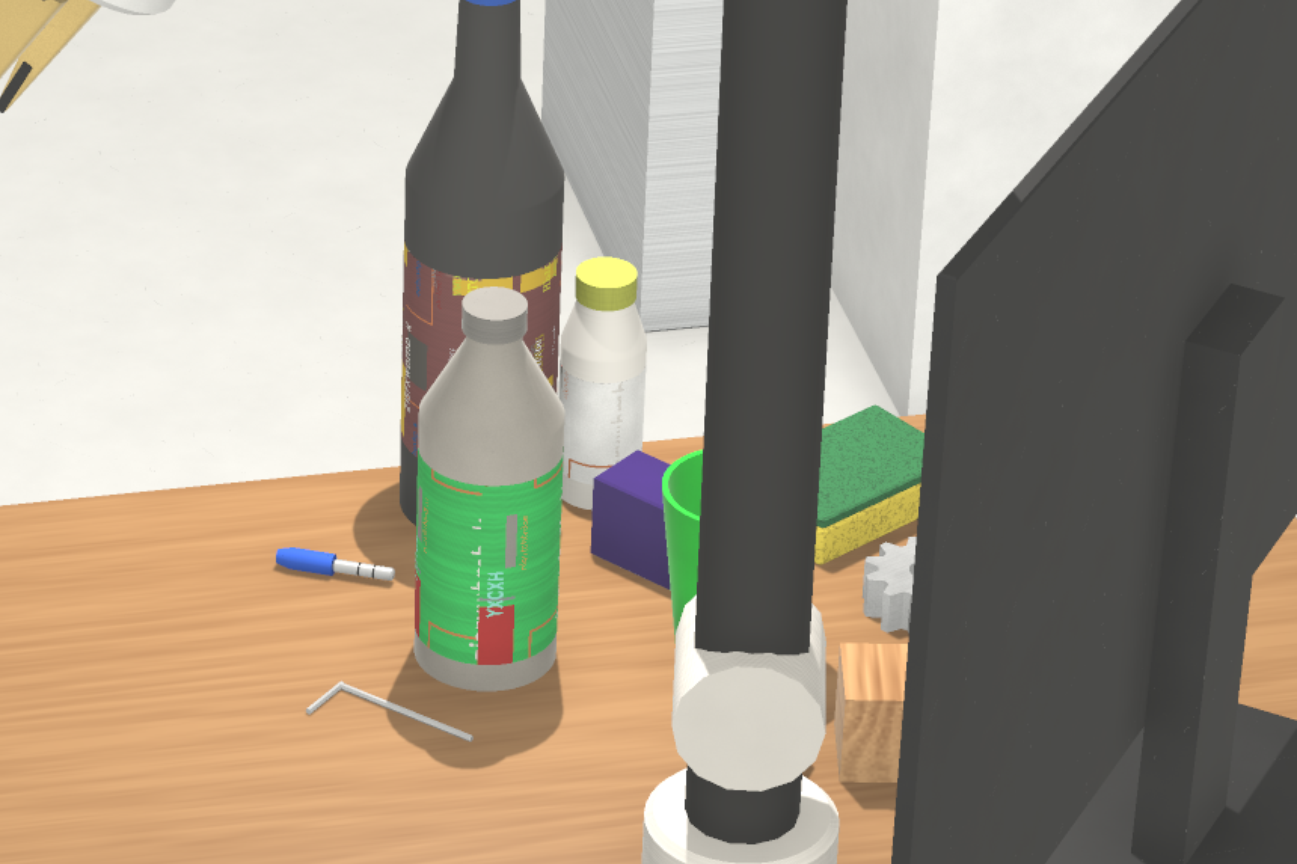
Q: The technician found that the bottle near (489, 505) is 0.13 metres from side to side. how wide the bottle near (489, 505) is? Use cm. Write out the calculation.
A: Real span = 13.0 cm (given)
There's nothing to calculate: the width is 13.0 cm.
